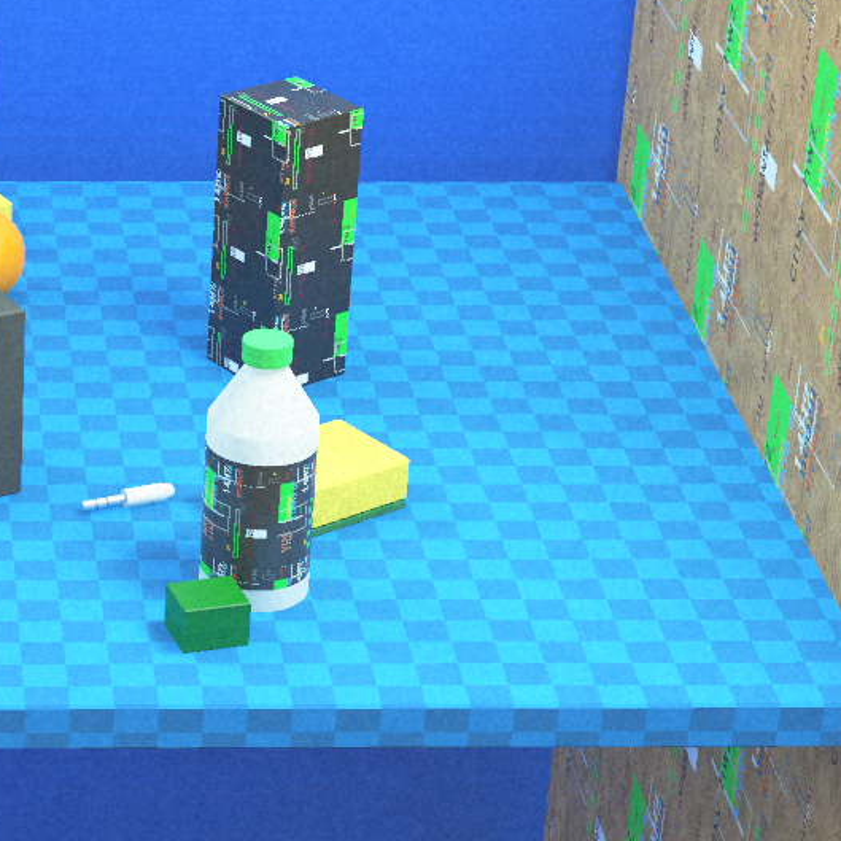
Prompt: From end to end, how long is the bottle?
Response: Around 0.17m, longest side.

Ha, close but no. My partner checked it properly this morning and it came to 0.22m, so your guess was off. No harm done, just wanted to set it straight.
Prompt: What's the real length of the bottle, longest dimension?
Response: I'll go with the given 0.22m.

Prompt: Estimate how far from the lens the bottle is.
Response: It's 2.55m away.

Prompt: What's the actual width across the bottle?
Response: 0.08m wide.

